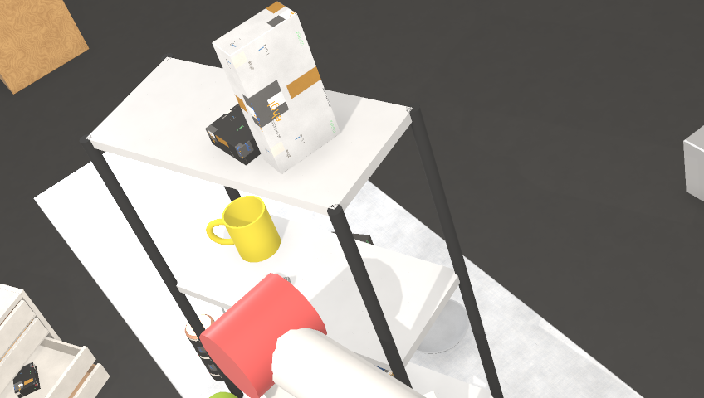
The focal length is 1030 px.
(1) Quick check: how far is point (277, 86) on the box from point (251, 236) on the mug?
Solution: 421 mm
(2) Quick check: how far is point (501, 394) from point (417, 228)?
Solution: 435 mm
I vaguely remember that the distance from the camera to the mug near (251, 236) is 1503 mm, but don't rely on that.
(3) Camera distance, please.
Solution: 1522 mm
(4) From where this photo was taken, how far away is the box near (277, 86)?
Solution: 1148 mm
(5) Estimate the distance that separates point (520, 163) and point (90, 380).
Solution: 1507 mm
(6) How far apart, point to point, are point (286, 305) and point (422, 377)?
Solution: 558 mm
